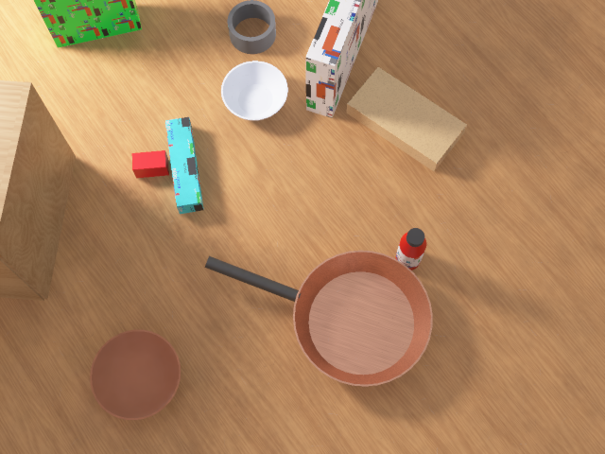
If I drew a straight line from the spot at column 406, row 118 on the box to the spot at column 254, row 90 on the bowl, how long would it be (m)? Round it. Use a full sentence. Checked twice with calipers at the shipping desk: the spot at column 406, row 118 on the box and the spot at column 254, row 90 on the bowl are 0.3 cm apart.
Roughly 0.3 m. The 0.3 cm figure must have the wrong number or unit.
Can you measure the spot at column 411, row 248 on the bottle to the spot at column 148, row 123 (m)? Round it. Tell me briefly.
I get 0.6 m.
